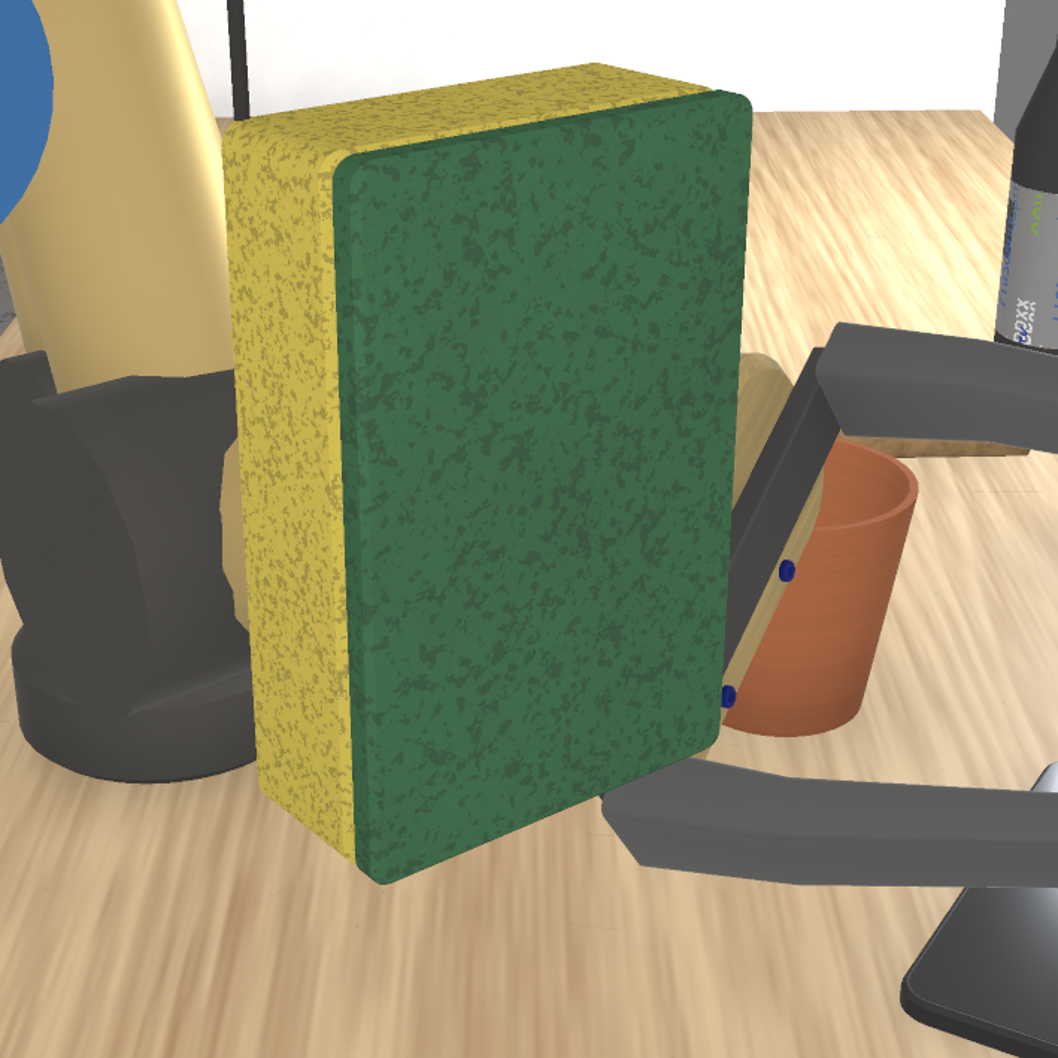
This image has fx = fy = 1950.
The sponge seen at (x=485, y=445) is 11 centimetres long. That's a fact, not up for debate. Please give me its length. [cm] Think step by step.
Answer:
True span = 11.0 cm (your figure)
So the length is 11.0 cm.
